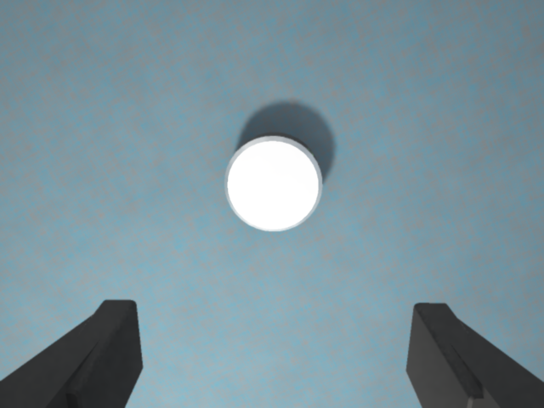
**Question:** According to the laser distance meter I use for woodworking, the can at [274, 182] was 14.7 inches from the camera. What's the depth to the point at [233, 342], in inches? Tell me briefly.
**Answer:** 18.4 inches from the camera.

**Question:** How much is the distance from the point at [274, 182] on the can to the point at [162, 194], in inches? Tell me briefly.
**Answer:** Straight line: 4.9 inches.

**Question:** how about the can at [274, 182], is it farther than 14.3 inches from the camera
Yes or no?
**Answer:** yes

